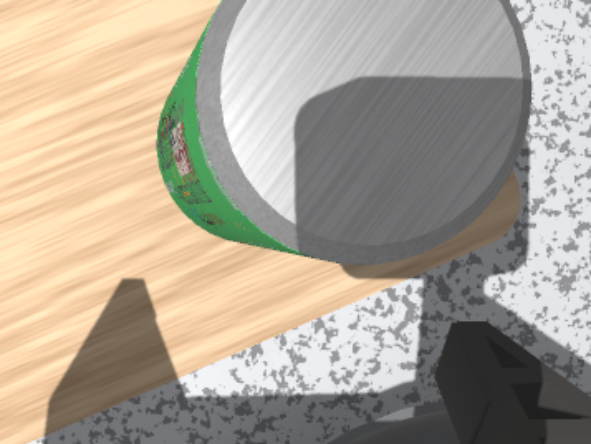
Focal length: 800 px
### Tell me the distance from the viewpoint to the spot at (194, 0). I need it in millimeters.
Roughly 270 mm from the viewpoint.

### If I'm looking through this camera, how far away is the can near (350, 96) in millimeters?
It's about 155 mm away.

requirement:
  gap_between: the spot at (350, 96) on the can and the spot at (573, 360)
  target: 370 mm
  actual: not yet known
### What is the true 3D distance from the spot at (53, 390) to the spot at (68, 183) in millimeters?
I get 70 mm.

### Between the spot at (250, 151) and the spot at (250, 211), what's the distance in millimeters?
Roughly 11 mm.

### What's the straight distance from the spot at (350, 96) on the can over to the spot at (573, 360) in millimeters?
Roughly 188 mm.

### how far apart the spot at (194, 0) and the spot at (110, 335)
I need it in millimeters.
The distance is about 115 mm.

